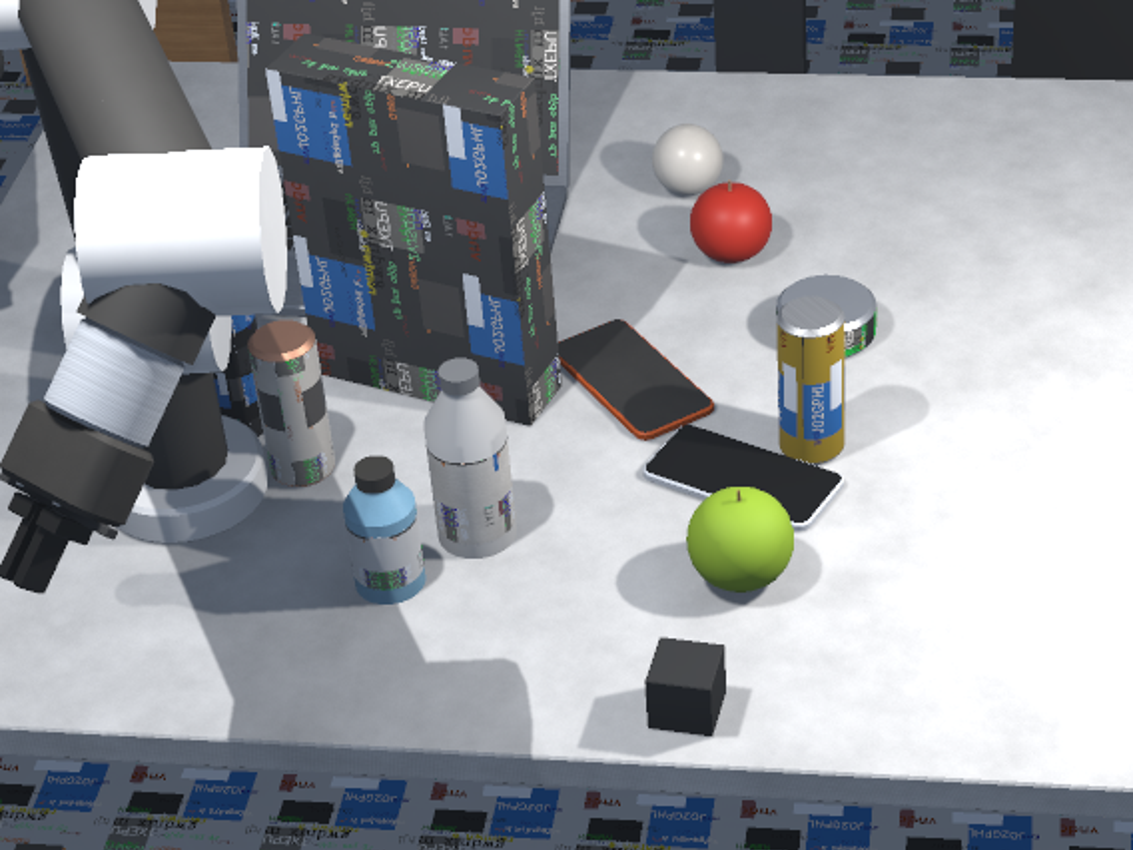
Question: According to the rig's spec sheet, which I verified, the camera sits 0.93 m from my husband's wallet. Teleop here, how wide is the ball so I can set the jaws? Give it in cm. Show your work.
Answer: Distance: about 235.1 cm
Endpoints: (653, 159), (723, 159)
Span in pixels = 723 - 653 = 70 px
Focal length: about 2570 px
Actual span = distance * span in pixels / focal length = 235.1 * 70 / 2570 = 6.4 cm
